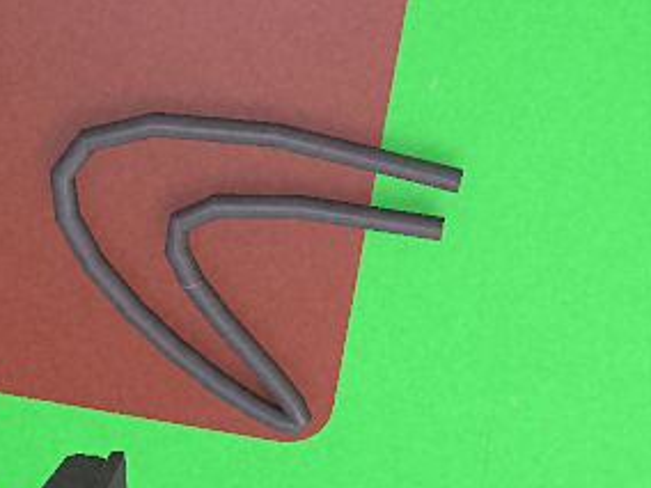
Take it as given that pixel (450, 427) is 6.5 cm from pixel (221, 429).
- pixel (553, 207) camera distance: 30.1 cm
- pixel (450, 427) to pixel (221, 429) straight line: 6.5 cm
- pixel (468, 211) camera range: 30.5 cm
